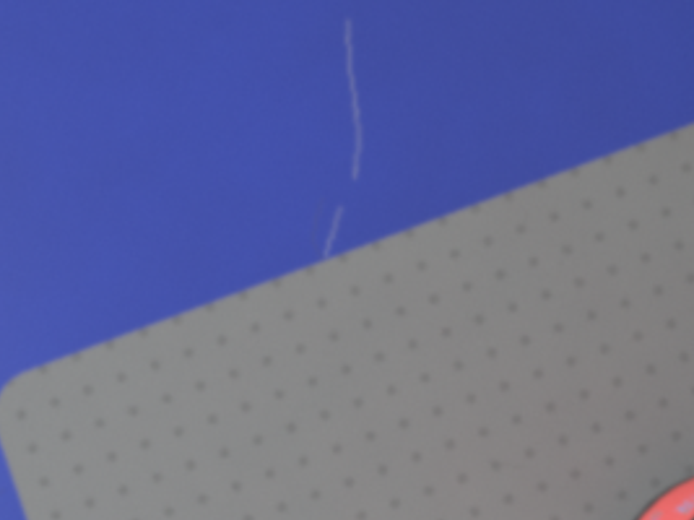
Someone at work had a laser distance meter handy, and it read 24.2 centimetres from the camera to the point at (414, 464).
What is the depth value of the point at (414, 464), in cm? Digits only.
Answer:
24.2
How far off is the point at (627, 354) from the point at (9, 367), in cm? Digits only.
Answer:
12.7
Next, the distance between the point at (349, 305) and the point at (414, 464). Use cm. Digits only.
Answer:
3.5
